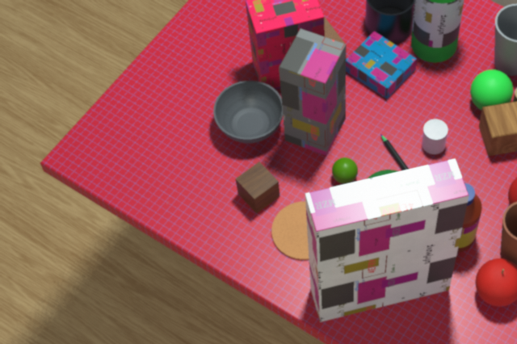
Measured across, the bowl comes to 0.11 m.
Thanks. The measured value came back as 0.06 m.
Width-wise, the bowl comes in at 0.06 m.
